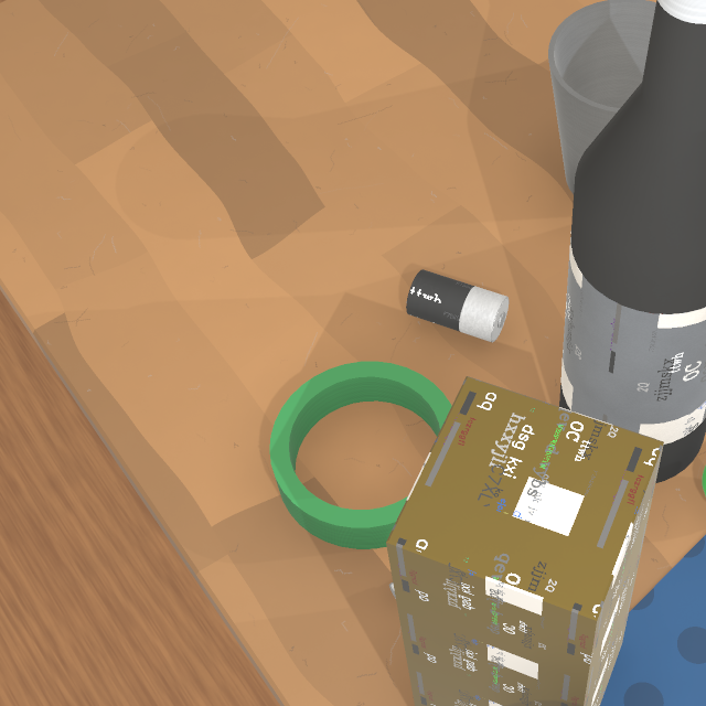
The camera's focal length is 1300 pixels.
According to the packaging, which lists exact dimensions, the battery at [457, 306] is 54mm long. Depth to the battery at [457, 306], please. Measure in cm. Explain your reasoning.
True span ≈ 5.4 cm (given)
Opposite edges: (409, 289), (505, 321)
Span in the image = √((505 − 409)² + (321 − 289)²) = 101 px
Distance from the camera = focal length × true span ÷ span in the image = 1300 × 5.4 ÷ 101 = 69.5 cm
